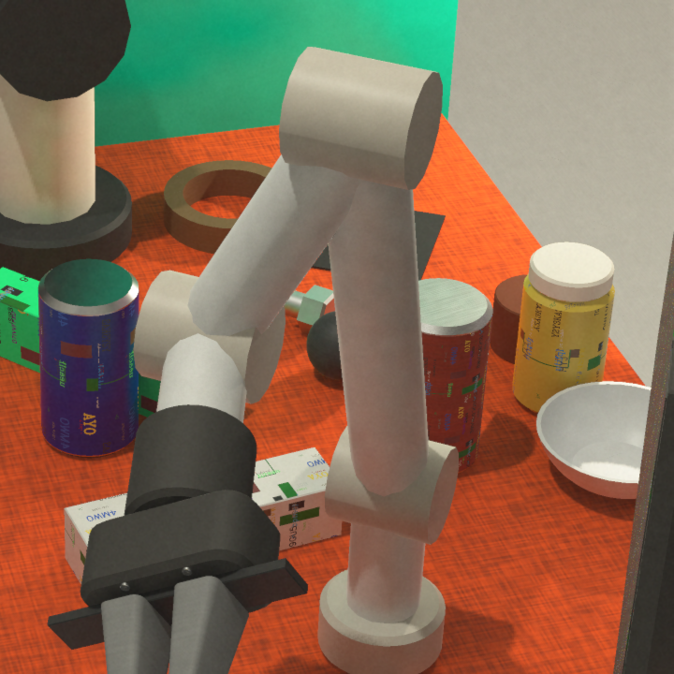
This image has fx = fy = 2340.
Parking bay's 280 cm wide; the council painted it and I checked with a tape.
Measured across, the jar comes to 6 cm.
